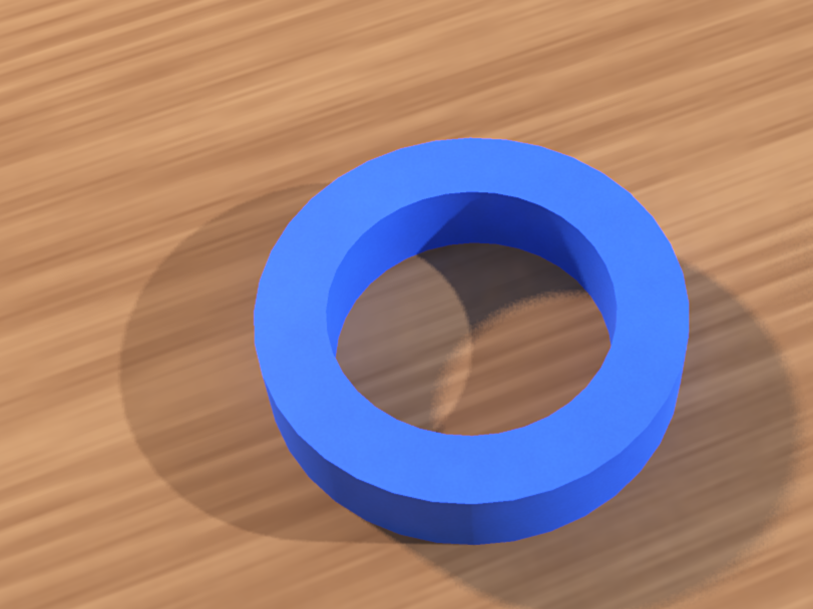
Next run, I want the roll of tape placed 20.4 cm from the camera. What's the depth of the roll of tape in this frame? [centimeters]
43.4 cm
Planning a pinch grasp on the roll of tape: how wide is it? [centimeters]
11.1 cm
